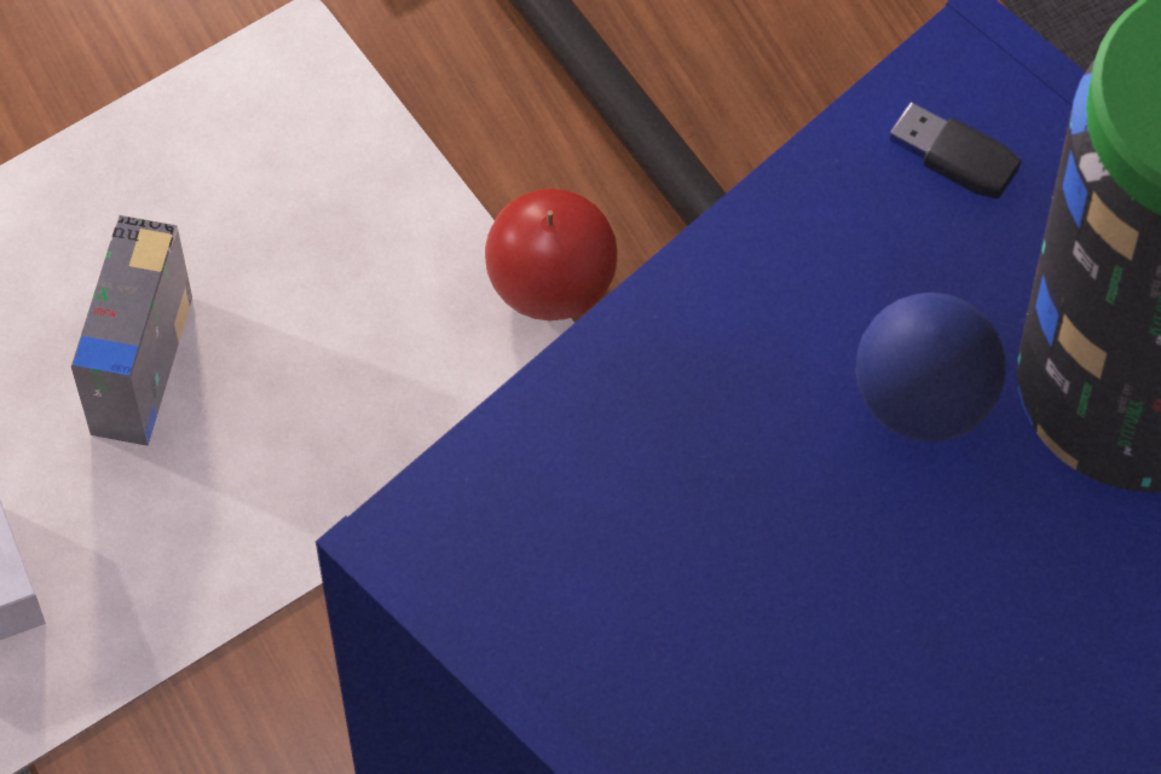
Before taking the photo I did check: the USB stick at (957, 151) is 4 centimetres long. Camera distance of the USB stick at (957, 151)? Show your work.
True size = 4.0 cm (given)
Endpoints: (899, 120), (1010, 180)
Apparent size = sqrt((1010 - 899)^2 + (180 - 120)^2) = 126 px
Focal length: about 3520 px
Depth = focal length * true size / apparent size = 3520 * 4.0 / 126 = 111.7 cm
